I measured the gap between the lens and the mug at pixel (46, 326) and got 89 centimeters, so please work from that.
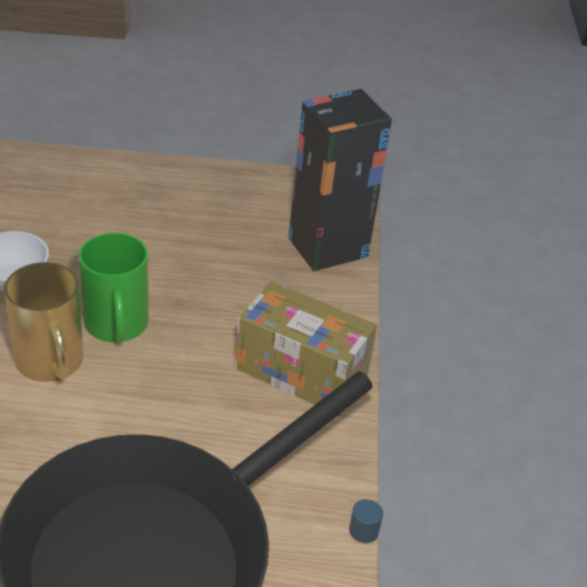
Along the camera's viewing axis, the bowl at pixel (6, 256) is 105.4 centimeters out.
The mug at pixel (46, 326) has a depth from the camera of 89 centimeters.
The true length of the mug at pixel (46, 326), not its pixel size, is 10.8 centimeters.
